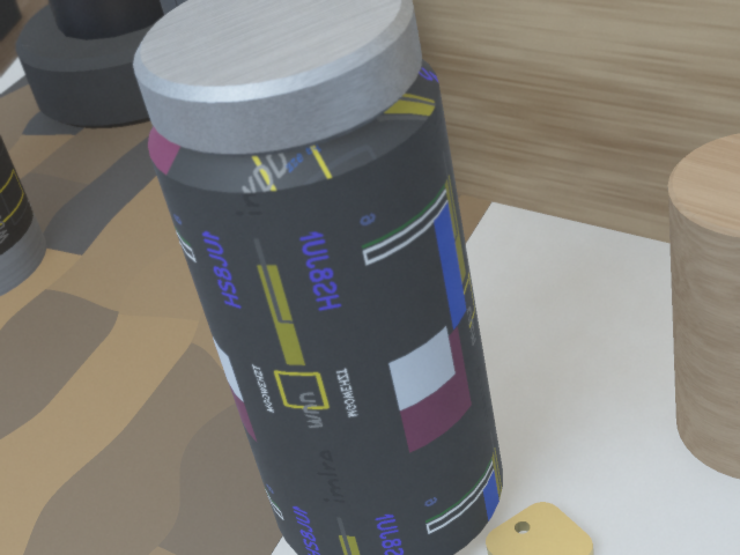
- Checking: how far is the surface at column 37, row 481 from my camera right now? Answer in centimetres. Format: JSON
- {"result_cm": 34.2}
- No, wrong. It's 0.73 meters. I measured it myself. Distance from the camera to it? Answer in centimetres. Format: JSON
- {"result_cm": 73}
